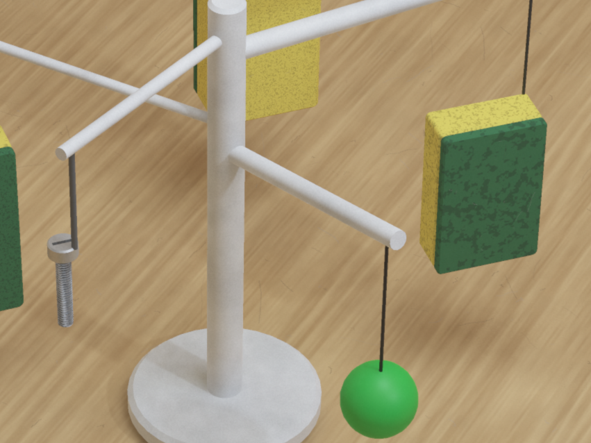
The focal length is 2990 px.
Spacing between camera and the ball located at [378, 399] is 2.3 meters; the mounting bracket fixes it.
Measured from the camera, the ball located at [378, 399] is 2.3 meters away.
